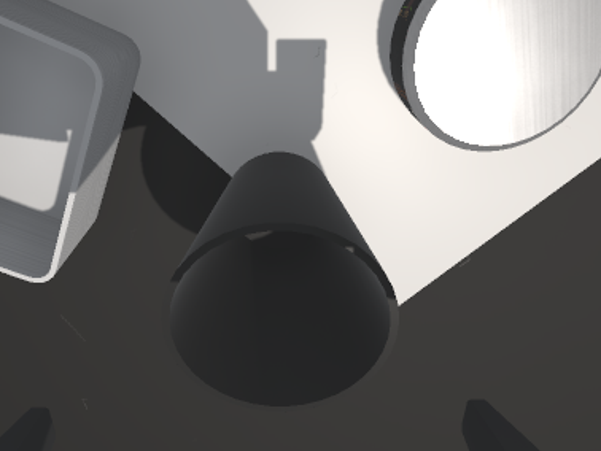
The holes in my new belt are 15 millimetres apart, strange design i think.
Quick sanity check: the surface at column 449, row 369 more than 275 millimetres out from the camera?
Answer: yes
